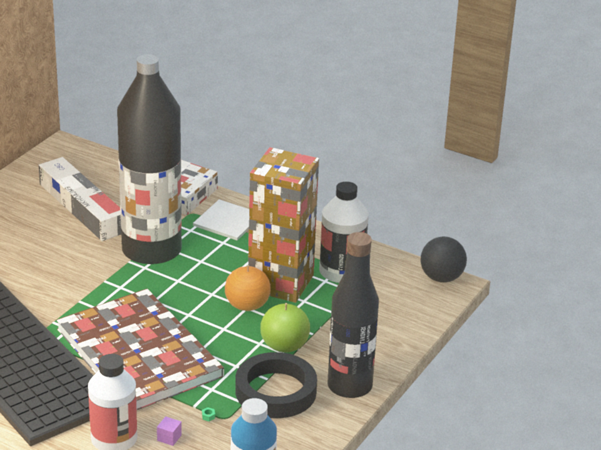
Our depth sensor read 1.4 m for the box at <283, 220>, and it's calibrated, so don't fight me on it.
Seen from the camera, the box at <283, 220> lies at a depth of 1.4 m.
